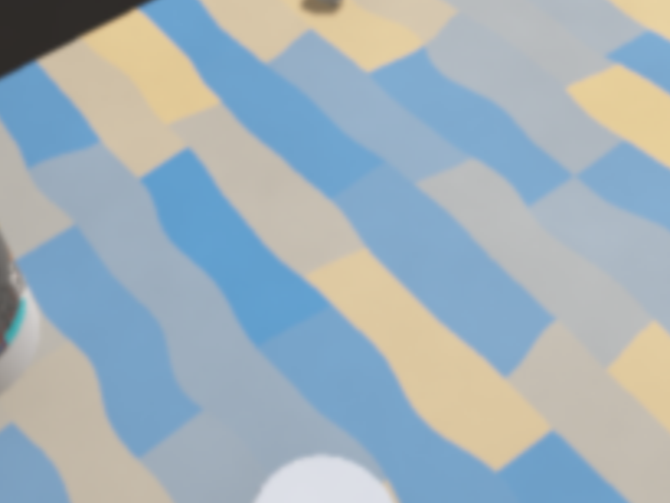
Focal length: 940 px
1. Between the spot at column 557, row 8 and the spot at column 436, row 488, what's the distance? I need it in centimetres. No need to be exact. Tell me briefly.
Just about 18 centimeters.
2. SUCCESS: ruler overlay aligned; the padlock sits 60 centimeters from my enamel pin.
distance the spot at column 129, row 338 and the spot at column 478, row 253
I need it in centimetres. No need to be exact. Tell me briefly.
About 10 centimeters, straight-line.
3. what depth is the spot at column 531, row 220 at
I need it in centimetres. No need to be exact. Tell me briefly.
Roughly 28 centimeters from the viewpoint.
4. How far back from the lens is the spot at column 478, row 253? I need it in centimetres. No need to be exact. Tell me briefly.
Approximately 27 centimeters.
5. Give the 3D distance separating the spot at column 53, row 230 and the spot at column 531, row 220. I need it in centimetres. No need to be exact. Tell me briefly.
Just about 14 centimeters.
